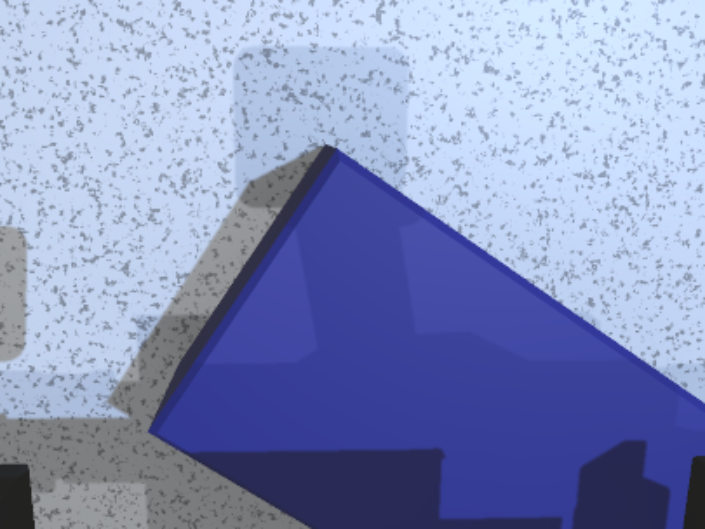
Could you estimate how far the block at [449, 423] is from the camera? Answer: 11.4 cm
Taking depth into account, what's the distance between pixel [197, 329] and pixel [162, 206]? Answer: 2.6 cm
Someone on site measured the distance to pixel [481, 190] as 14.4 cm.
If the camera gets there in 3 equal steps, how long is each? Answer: 4.8 cm
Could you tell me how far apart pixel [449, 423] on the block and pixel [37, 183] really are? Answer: 9 cm
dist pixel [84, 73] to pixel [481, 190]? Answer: 8 cm
